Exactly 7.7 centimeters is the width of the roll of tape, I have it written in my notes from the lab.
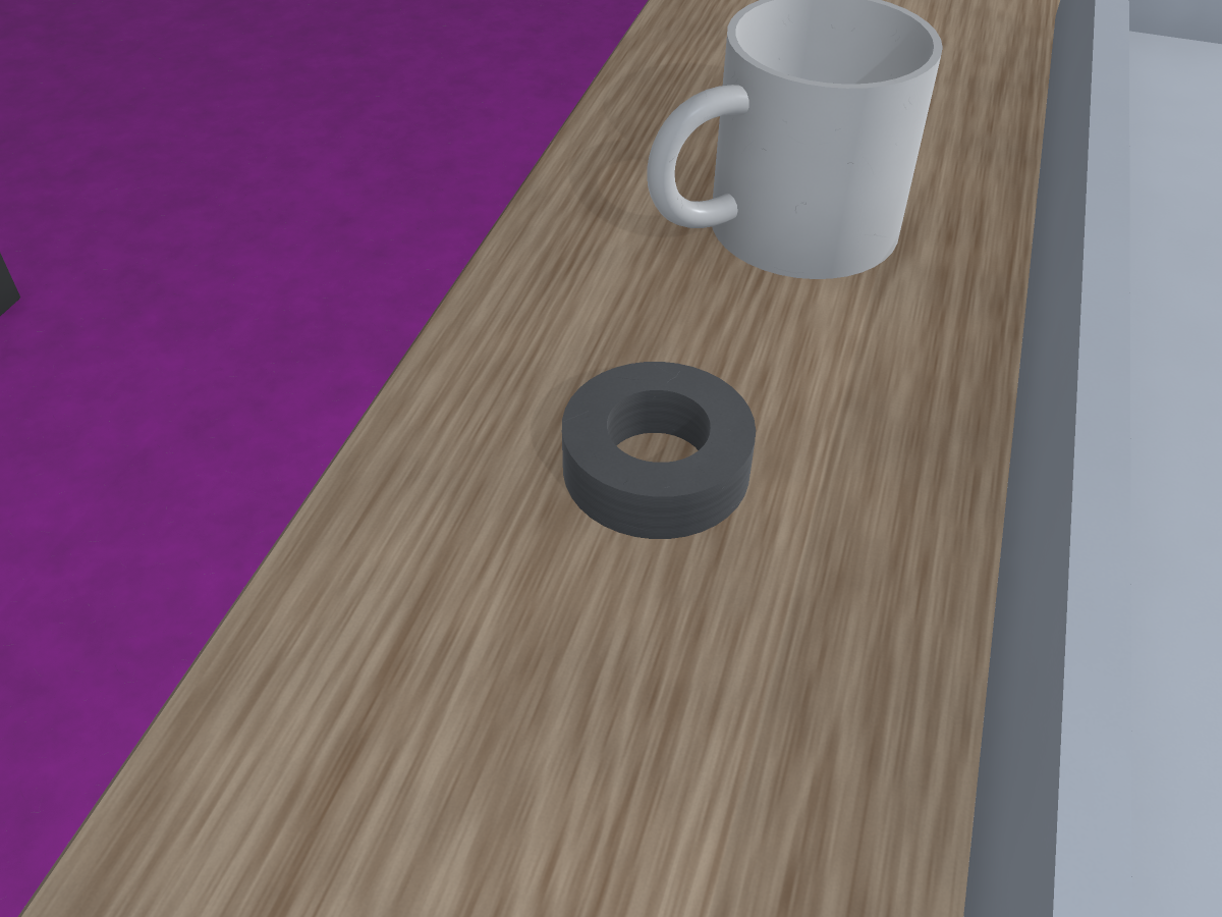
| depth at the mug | 52 centimeters. |
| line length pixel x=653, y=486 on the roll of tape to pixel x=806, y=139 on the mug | 19.5 centimeters. |
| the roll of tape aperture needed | 7.7 centimeters. |
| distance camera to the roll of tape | 43.7 centimeters. |
